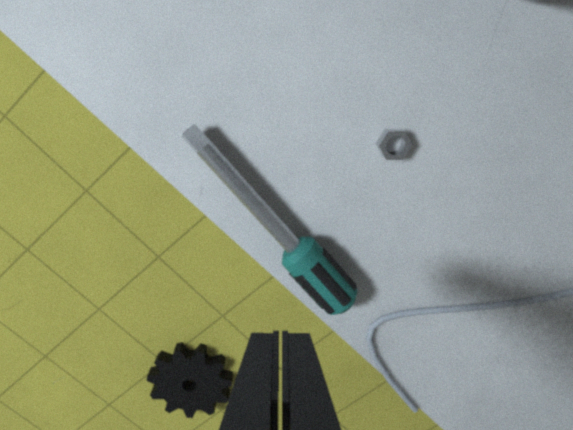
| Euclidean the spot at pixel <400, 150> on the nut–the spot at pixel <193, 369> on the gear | 159 millimeters |
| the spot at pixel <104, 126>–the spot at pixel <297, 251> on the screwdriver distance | 106 millimeters |
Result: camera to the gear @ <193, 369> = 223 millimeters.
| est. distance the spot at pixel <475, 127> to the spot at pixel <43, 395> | 279 millimeters |
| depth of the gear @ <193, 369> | 223 millimeters |
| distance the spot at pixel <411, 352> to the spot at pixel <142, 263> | 156 millimeters |
